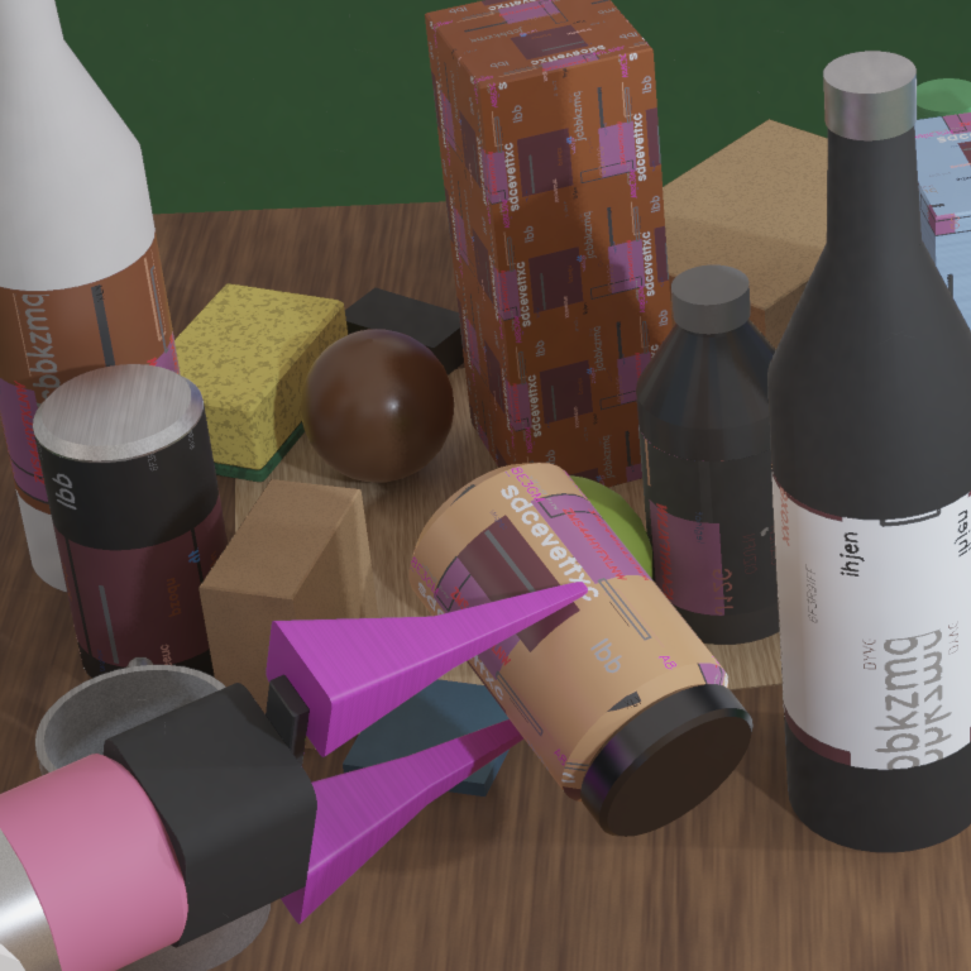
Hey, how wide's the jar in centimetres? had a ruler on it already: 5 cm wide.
5 cm

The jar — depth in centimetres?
77.6 cm

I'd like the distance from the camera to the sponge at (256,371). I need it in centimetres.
105 cm

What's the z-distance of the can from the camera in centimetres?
91.3 cm

